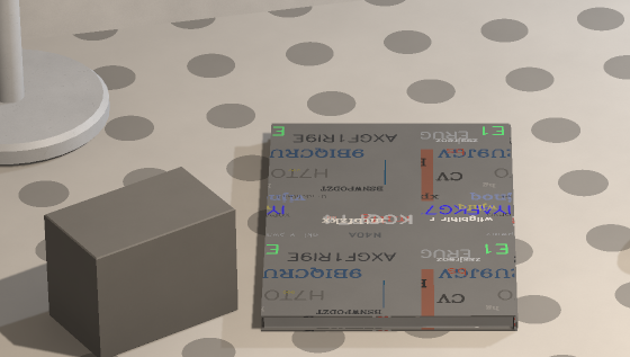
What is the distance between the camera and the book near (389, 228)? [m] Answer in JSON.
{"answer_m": 2.3}
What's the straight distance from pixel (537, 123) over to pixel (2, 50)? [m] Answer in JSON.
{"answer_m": 0.3}
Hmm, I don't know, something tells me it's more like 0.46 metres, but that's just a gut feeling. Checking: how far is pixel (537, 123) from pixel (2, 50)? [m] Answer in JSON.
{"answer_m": 0.3}
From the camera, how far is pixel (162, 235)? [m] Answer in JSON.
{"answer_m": 2.2}
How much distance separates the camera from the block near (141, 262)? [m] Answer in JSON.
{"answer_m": 2.19}
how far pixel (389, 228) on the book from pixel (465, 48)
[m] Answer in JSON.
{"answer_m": 0.21}
